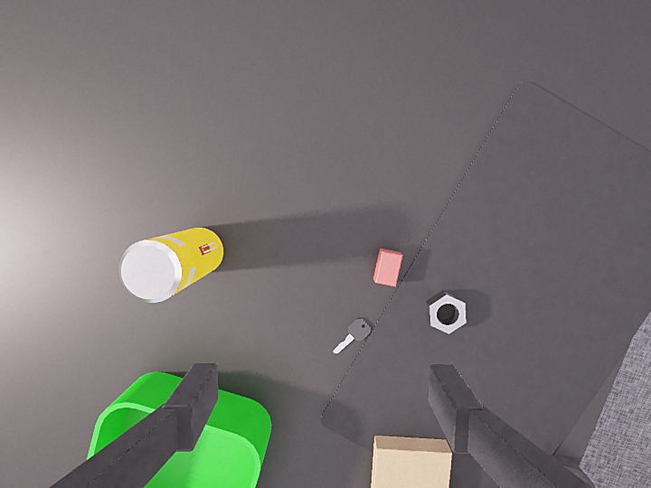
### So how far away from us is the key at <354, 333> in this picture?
18.5 in

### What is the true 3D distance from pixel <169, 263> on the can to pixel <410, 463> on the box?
13.7 in

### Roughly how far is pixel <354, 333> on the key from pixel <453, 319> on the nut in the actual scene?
4.4 in

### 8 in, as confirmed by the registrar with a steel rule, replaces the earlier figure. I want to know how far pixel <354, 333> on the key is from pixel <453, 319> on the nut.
8 in

